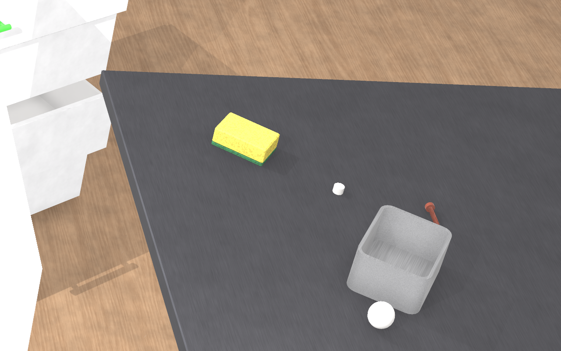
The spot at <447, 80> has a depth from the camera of 4.38 m.
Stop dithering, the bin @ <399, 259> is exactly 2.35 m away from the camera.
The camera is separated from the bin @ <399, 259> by 2.35 m.
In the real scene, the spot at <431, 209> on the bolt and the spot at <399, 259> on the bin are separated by 0.14 m, point to point.
